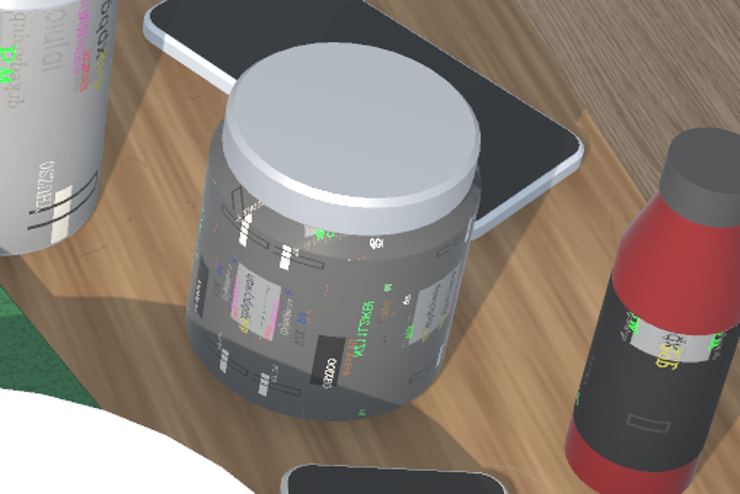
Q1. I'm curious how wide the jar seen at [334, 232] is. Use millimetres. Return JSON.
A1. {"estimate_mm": 83}

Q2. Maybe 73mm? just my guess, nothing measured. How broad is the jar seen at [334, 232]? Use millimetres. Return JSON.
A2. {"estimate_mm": 83}

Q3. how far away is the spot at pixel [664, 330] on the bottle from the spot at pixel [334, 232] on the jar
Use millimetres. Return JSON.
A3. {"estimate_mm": 103}

